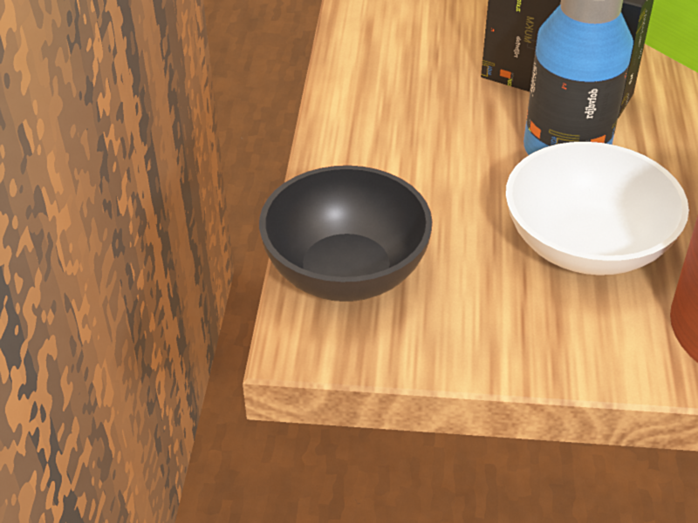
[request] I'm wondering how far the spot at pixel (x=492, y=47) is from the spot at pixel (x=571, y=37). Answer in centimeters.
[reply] 10 cm
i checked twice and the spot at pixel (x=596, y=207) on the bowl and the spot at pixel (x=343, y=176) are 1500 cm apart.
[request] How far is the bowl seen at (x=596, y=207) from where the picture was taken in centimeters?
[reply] 56.4 cm
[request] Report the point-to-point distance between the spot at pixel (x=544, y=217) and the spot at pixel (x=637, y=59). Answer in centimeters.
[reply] 12.4 cm
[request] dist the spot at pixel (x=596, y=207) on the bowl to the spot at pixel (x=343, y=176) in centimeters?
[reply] About 13.3 cm, going by the photo. Is 1500 cm a typo?
